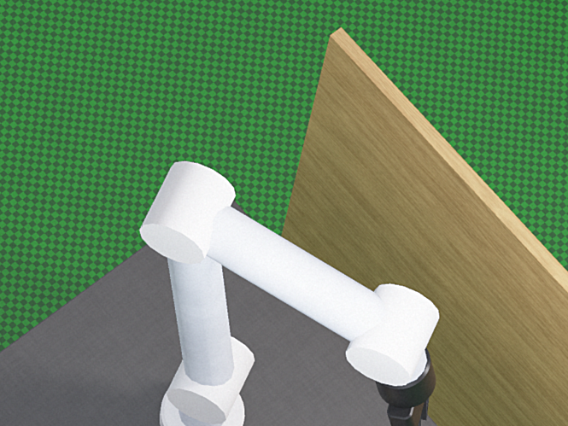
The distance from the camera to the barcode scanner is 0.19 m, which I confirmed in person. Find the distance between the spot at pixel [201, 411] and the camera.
5.31 m

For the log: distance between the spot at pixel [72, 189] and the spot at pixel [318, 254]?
0.67 m

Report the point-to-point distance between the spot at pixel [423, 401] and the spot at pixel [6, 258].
1.54 m

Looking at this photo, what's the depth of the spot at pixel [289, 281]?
4.91 m

